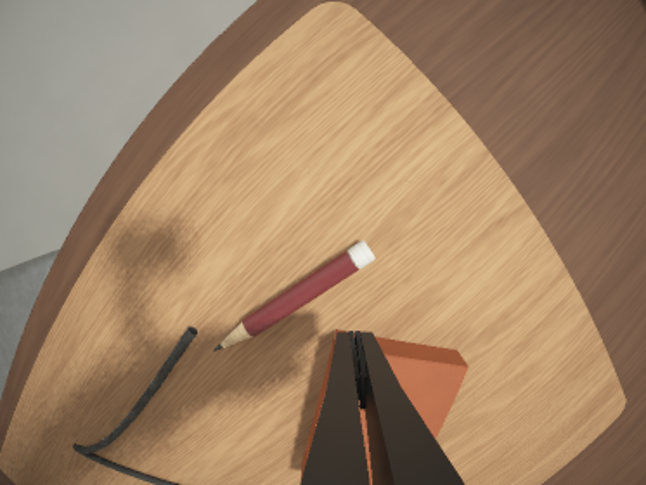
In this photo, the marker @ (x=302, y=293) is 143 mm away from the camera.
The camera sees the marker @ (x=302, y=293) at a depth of 143 mm.
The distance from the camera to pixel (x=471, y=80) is 136 mm.
